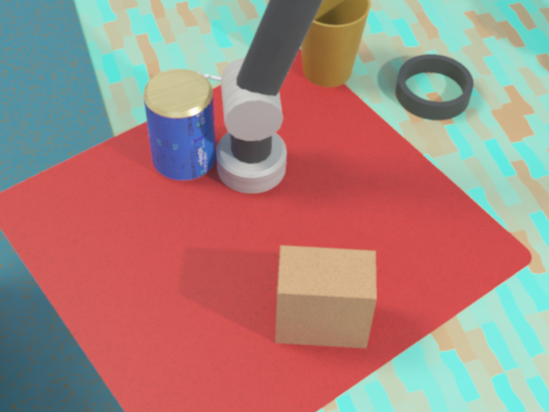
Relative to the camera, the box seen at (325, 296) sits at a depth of 79.9cm.
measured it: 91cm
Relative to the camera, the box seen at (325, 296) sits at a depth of 91cm.
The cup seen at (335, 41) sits 116.9cm from the camera.
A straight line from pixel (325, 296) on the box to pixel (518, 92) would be 51.8cm long.
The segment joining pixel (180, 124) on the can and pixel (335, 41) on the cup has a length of 25.7cm.
